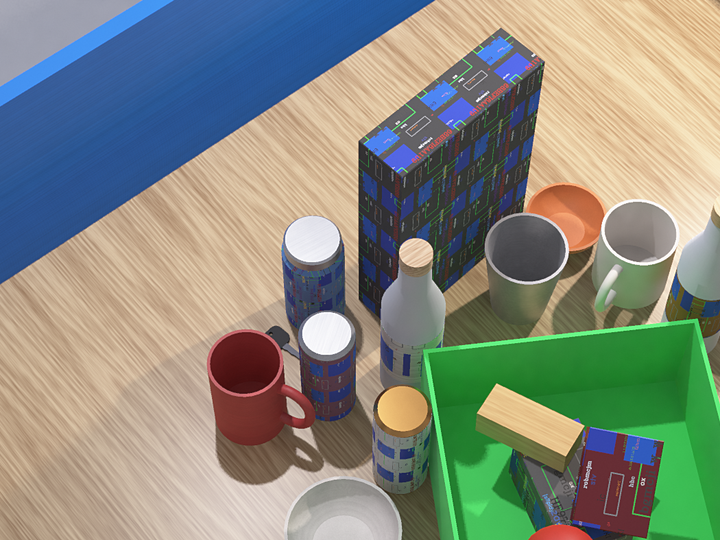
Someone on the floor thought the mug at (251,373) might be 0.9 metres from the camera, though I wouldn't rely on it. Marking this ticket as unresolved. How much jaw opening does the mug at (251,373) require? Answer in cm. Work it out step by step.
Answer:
Distance from the camera ≈ 161.3 cm
Edges: (211, 400), (284, 374)
Apparent size = √((284 − 211)² + (400 − 374)²) = 77 px
Focal length ≈ 1740 px
Actual size = distance from the camera × apparent size / focal length = 161.3 × 77 / 1740 = 7.1 cm
